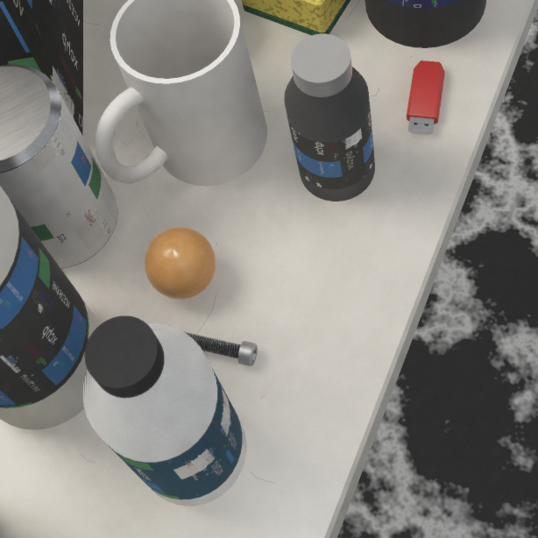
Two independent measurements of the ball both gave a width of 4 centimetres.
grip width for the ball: 4 centimetres
